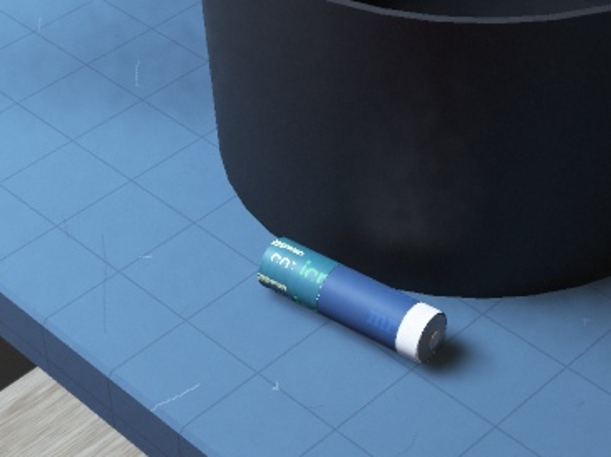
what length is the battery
approx. 68mm
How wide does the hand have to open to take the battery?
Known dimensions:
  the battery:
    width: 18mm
18mm
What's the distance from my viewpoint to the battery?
approx. 554mm
